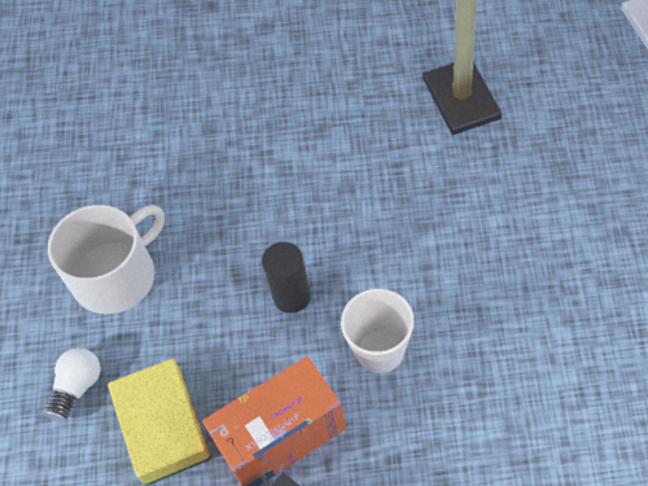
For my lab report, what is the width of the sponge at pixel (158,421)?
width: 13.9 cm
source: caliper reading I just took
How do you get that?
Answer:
Actual span = 13.9 cm, as given
So the width is 13.9 cm.
